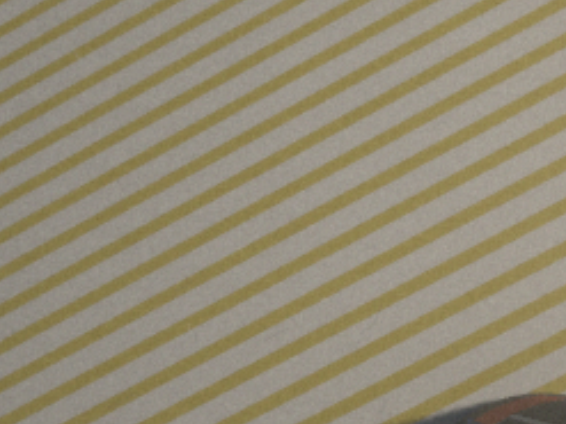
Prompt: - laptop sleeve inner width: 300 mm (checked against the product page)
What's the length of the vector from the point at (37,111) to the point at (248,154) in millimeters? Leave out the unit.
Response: 78

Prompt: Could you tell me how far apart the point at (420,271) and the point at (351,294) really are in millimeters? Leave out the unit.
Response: 23

